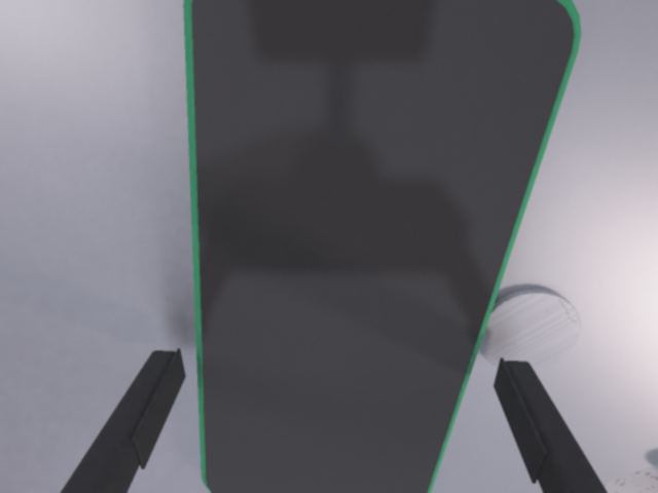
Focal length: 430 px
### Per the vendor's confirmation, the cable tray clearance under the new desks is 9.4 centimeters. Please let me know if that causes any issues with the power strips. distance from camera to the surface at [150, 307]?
11.3 centimeters.

